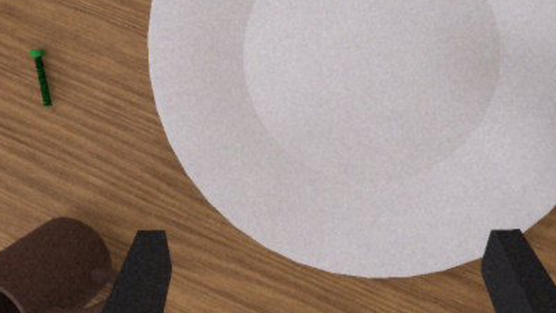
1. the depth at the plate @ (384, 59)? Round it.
31 cm from the camera.
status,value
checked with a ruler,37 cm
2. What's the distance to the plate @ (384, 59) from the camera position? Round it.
It's 37 cm away.
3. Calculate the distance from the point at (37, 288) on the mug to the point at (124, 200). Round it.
It comes to 10 cm.
